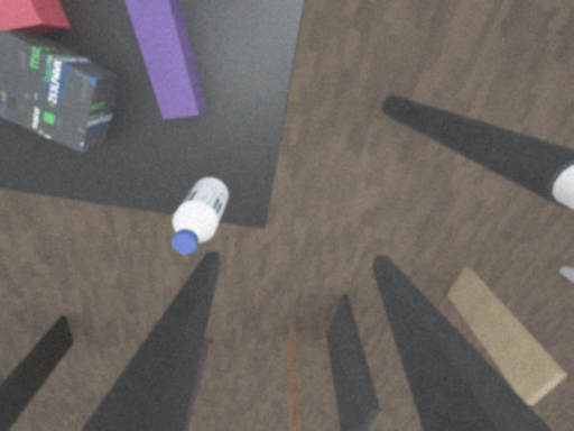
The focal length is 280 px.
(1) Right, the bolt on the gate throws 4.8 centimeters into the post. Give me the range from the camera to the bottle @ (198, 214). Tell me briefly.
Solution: Roughly 36.8 centimeters from the viewpoint.
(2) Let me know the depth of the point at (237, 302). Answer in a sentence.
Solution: The point at (237, 302) sits about 180.2 centimeters away.
